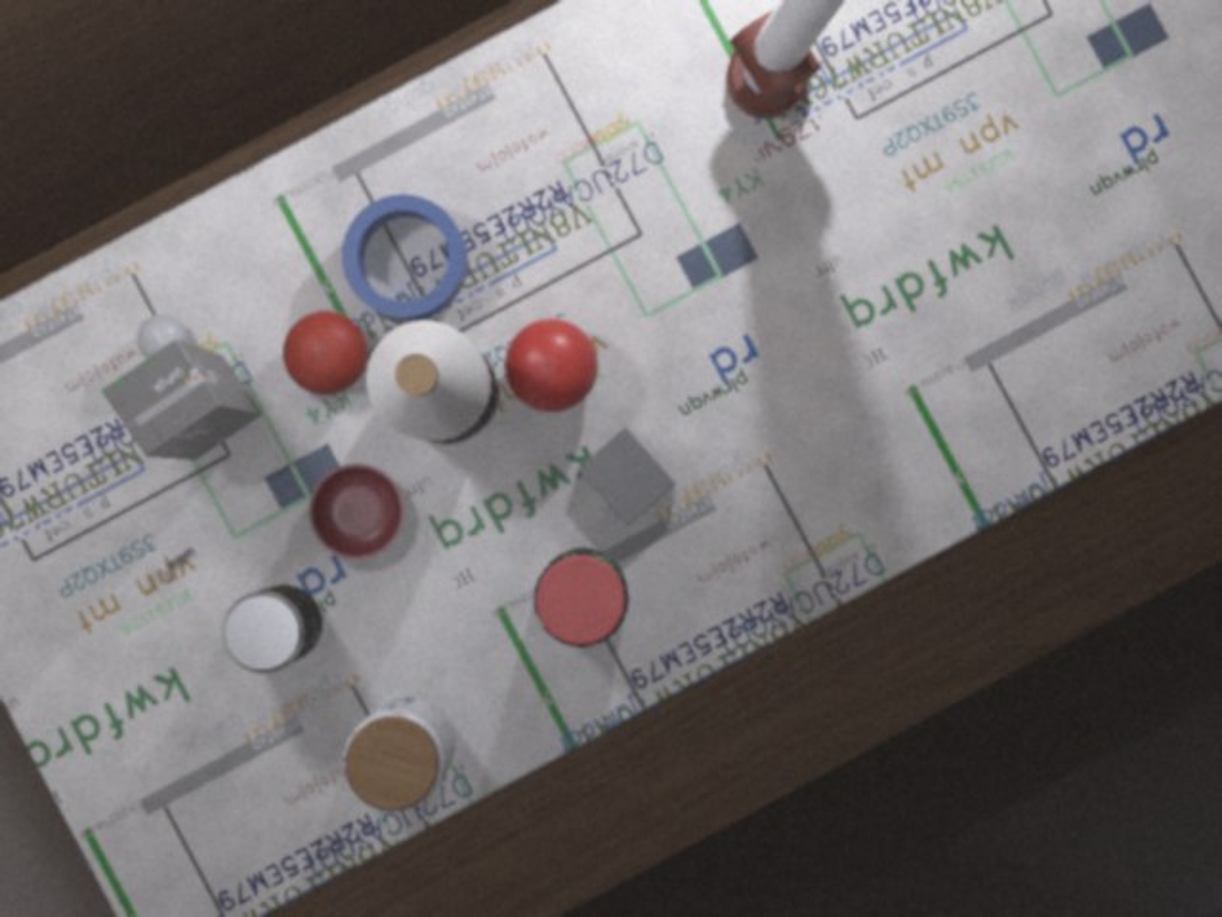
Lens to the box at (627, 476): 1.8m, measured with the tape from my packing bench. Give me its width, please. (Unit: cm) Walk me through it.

Depth ≈ 180.0 cm, as given
Edges: (602, 449), (650, 503)
Span in pixels = √((650 - 602)² + (503 - 449)²) = 72 px
Focal length ≈ 2160 px
Physical span = depth × span in pixels / focal length = 180.0 × 72 / 2160 = 6.0 cm
